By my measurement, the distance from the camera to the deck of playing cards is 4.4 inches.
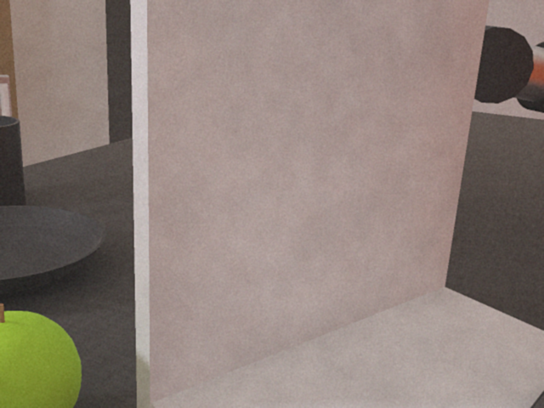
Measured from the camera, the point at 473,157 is 43.1 inches away.
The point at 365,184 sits 16.9 inches from the camera.
